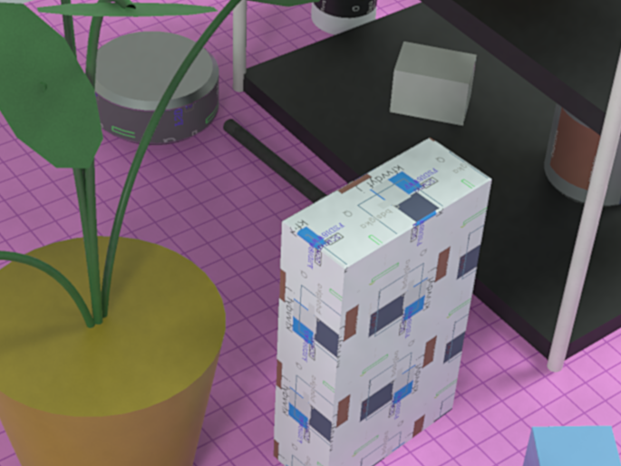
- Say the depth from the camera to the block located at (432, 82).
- It's roughly 93.1 cm from the lens.
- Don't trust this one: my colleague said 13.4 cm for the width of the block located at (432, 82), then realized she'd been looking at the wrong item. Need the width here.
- It measures about 5.1 cm.
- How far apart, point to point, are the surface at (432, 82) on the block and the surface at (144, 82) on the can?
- Estimated: 18.5 cm.
